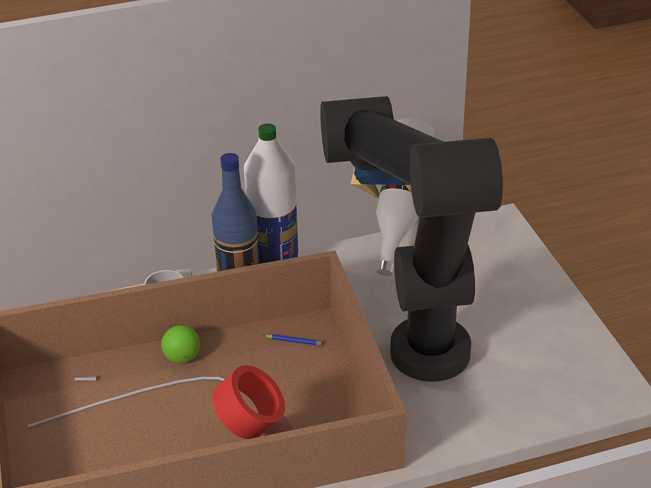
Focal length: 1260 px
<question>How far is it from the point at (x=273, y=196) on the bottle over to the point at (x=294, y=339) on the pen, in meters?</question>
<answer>0.25</answer>
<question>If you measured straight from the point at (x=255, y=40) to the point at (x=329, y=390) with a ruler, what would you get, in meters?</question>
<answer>0.71</answer>
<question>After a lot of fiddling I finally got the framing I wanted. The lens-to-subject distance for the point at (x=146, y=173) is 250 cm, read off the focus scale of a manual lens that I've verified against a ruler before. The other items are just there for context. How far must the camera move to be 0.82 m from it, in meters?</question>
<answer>1.68</answer>
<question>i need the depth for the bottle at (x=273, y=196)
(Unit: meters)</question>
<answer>2.17</answer>
